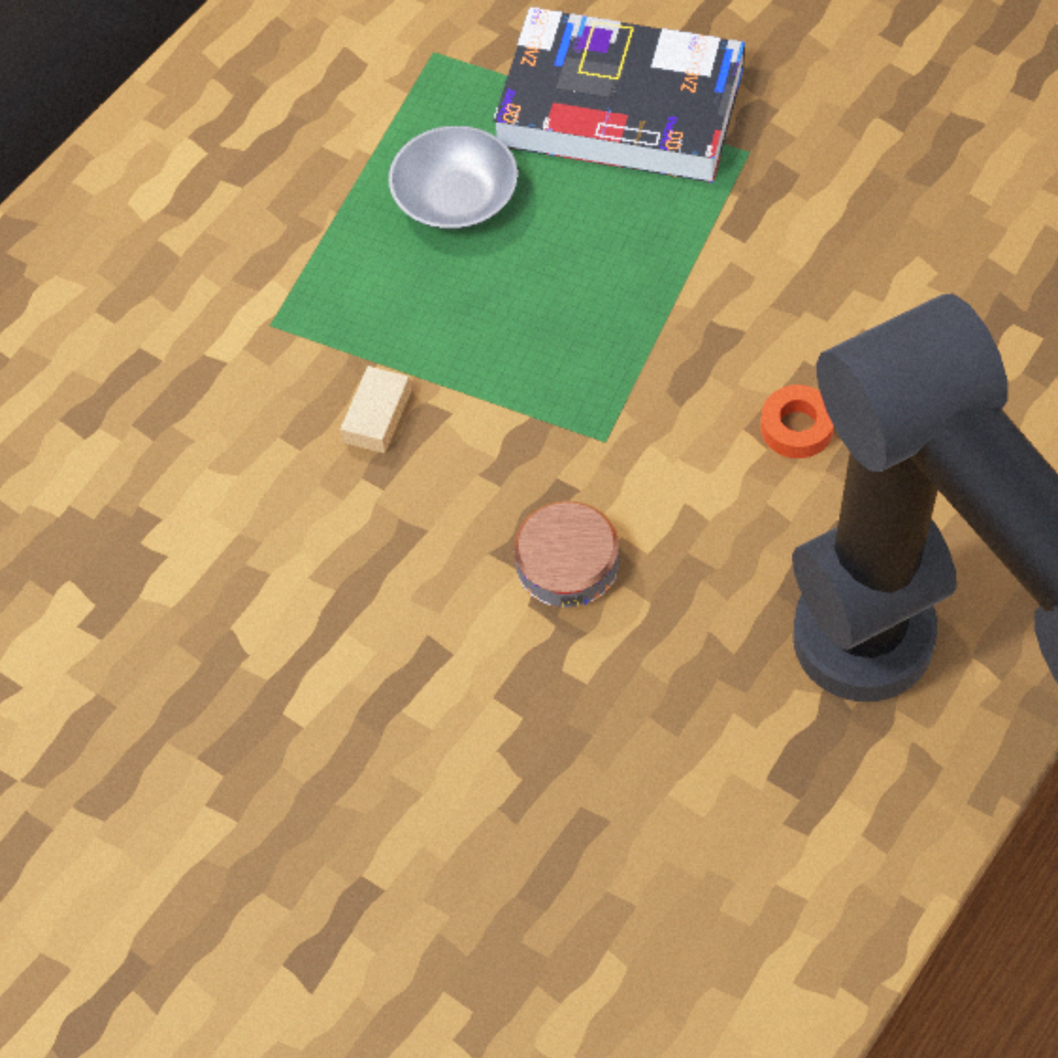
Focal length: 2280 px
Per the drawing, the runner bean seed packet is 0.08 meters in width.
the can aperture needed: 0.08 meters.
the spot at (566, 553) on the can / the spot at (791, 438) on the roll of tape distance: 0.22 meters.
